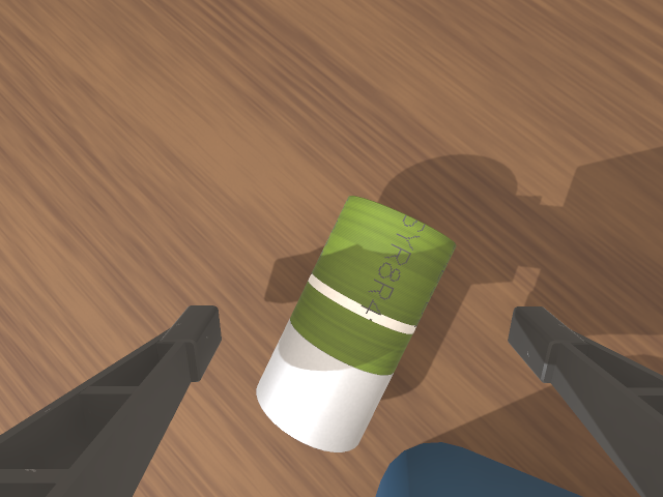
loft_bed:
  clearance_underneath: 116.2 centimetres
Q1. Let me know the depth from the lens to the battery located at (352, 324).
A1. 8.3 centimetres.

